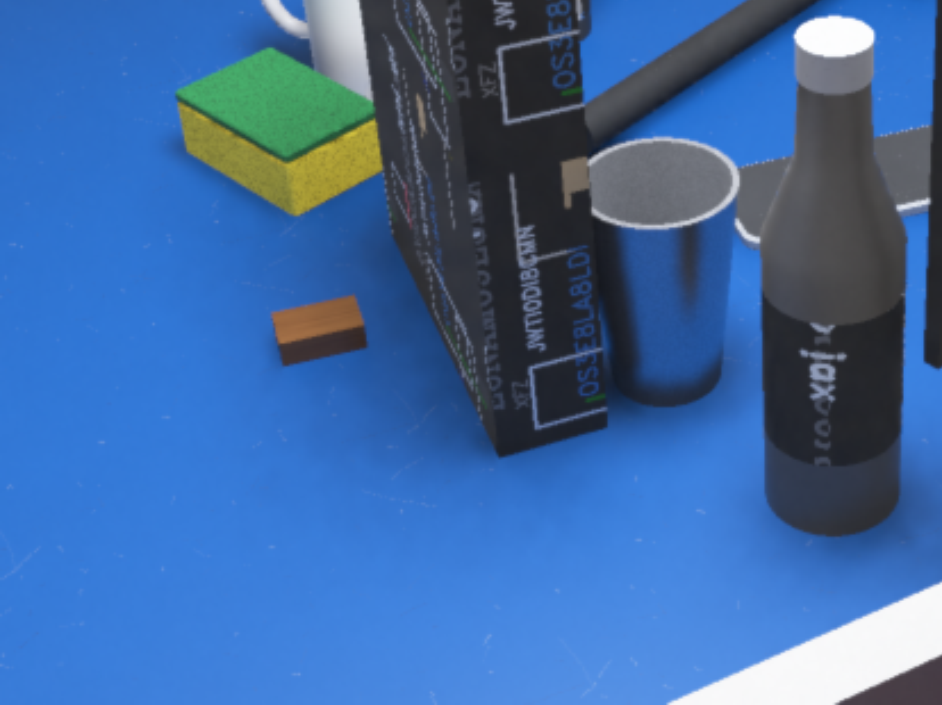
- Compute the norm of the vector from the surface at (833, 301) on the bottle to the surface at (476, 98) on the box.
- 6.5in
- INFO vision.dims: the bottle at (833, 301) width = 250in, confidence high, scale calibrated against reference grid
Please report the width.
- That 250in doesn't fit this picture. I'd estimate 2.3in.
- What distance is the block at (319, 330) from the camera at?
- 38.5in
